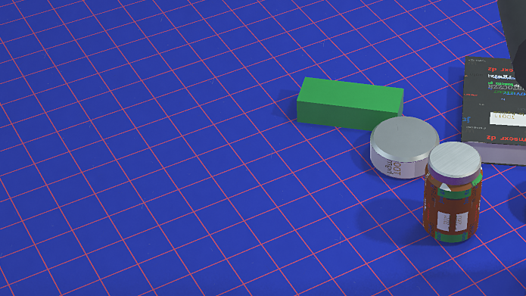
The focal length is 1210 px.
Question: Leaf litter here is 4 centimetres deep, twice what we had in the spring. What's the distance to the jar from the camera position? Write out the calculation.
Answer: Real size ≈ 6.3 cm
Edge pixels: (424, 190), (480, 193)
Size in pixels = √((480 - 424)² + (193 - 190)²) = 56 px
Distance = focal length × real size / size in pixels = 1210 × 6.3 / 56 = 136.1 cm
